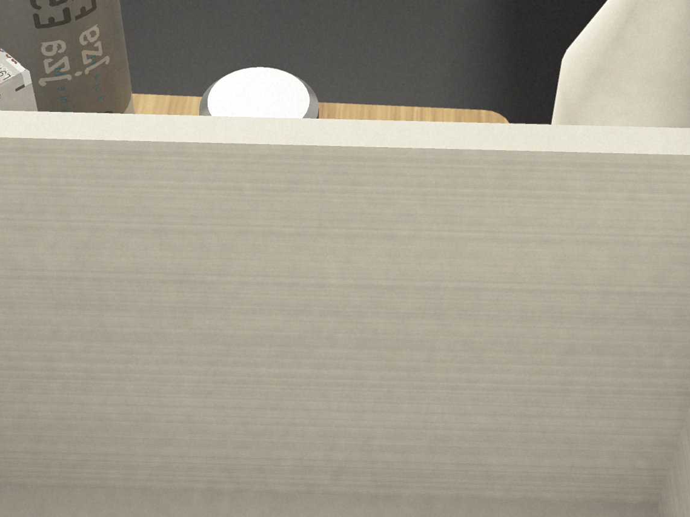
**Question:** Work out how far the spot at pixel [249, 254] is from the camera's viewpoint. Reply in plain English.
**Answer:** The depth at the spot at pixel [249, 254] is 50 centimeters.

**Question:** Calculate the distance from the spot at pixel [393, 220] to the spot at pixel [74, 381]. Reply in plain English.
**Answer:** The spot at pixel [393, 220] and the spot at pixel [74, 381] are 16.3 centimeters apart.

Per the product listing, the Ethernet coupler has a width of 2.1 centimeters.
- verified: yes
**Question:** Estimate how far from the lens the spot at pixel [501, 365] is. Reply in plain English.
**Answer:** The distance between the lens and the spot at pixel [501, 365] is 54.6 centimeters.

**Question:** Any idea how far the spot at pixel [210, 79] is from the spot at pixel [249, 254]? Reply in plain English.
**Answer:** Going straight from the spot at pixel [210, 79] to the spot at pixel [249, 254] covers 154.7 centimeters.

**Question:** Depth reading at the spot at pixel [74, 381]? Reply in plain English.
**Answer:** Along the camera's viewing axis, the spot at pixel [74, 381] is 56.1 centimeters out.

